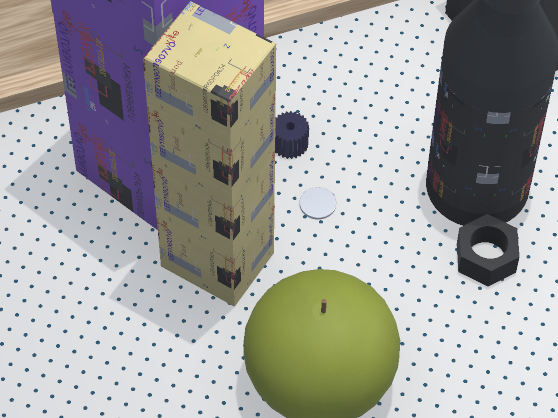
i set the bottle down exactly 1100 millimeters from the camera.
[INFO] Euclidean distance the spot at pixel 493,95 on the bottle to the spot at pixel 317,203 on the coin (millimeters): 175
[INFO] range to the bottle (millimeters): 1100
